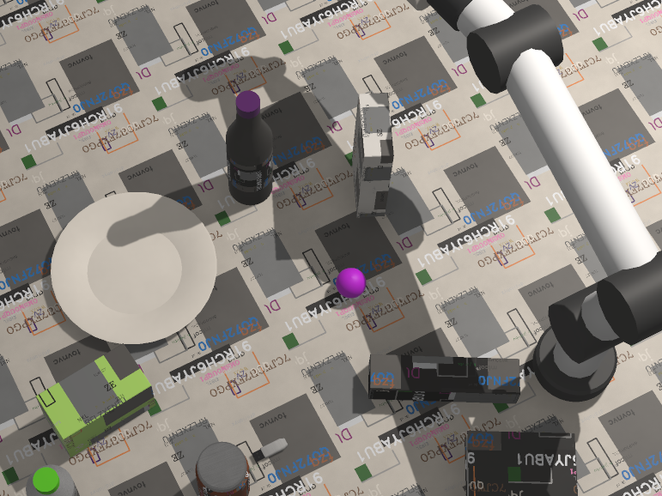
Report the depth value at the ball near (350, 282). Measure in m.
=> 1.99
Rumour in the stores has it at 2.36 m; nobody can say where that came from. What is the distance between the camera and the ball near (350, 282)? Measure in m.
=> 1.99
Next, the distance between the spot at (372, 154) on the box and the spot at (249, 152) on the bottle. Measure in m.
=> 0.16
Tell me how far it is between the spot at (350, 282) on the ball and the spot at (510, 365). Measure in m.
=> 0.23
